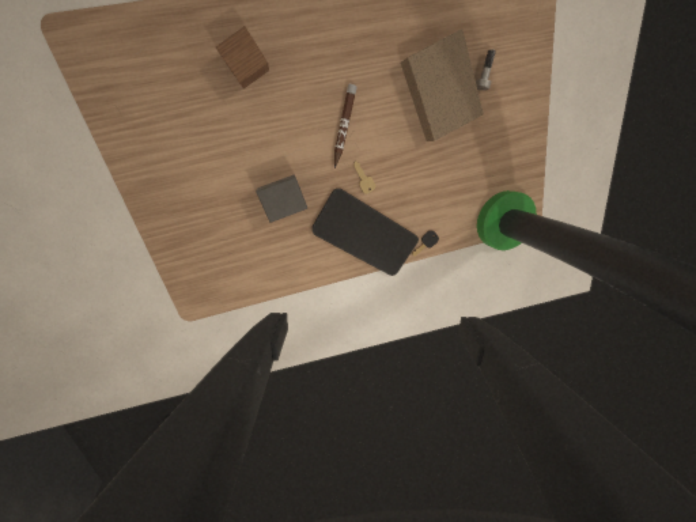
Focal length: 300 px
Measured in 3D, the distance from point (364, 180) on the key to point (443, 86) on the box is 14.3 centimeters.
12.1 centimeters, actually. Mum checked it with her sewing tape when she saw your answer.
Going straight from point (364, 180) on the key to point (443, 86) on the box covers 12.1 centimeters.
